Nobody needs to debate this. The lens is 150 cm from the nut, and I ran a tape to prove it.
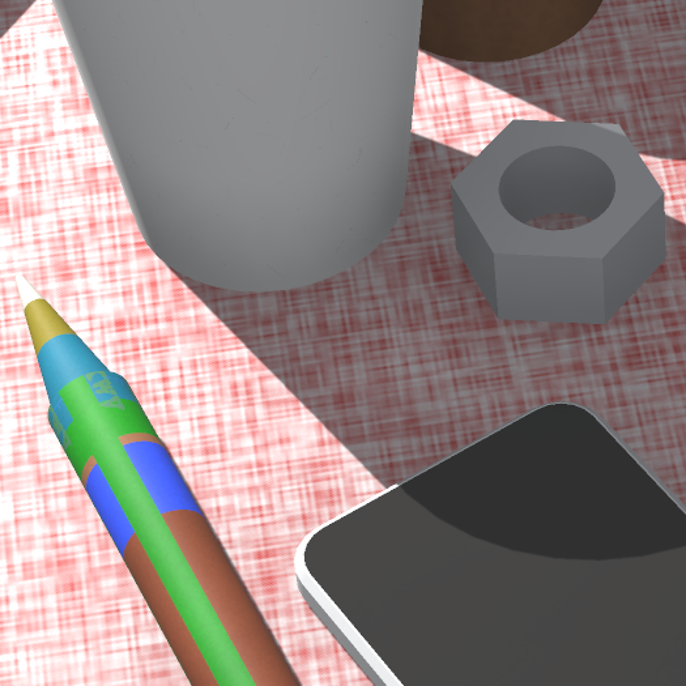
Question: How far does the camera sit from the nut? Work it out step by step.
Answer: Distance ≈ 150.0 cm (your figure)
There's nothing to calculate: the depth is 150.0 cm.
